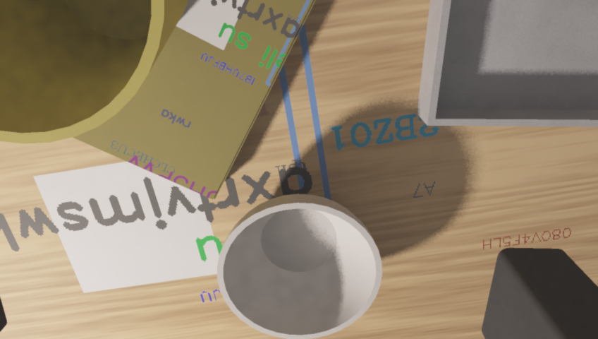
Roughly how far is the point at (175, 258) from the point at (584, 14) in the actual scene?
~241 mm
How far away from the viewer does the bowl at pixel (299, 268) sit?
~263 mm
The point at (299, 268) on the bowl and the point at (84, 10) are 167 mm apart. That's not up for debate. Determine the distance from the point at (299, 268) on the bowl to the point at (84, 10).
167 mm
